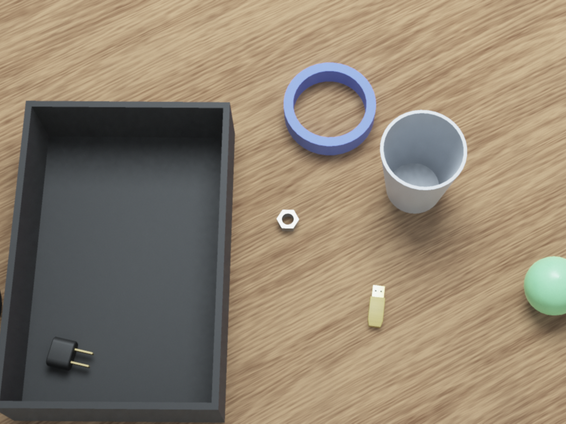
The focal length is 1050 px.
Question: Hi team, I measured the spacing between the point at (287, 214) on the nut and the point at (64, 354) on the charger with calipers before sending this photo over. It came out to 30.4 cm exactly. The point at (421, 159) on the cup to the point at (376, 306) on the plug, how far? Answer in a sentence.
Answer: I get 19.1 cm.

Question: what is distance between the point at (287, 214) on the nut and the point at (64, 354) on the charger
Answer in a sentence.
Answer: It comes to 30.4 cm.

